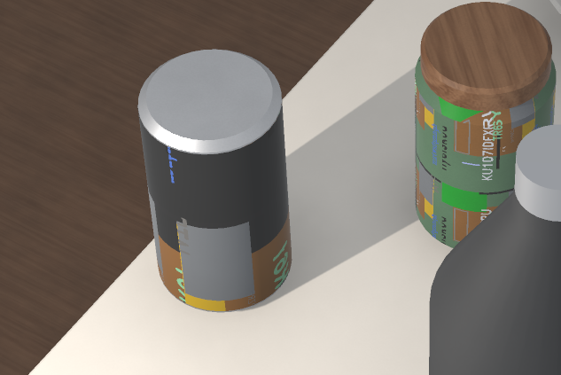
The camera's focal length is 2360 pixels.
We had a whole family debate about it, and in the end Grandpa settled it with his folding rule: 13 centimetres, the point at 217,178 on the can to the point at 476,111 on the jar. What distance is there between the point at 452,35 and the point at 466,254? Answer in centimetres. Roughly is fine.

Taking depth into account, the point at 452,35 and the point at 466,254 are 30 centimetres apart.

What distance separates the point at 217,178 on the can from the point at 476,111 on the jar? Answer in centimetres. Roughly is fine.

From the point at 217,178 on the can to the point at 476,111 on the jar it is 13 centimetres.

